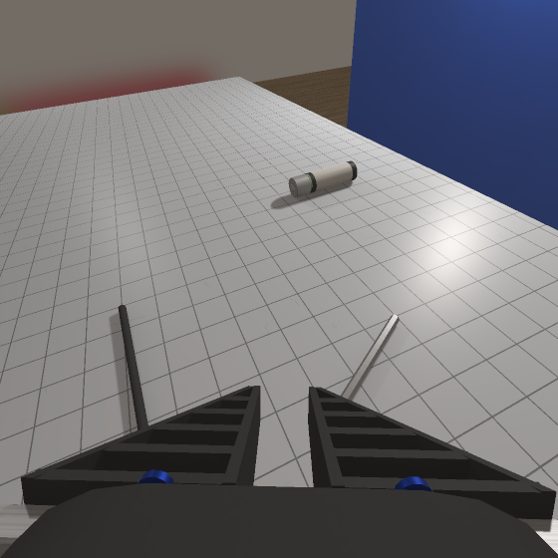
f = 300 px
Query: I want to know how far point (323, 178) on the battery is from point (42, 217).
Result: 10.5 inches.
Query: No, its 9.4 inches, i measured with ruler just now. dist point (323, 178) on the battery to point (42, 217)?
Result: 9.4 inches.
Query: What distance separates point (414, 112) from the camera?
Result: 24.6 inches.
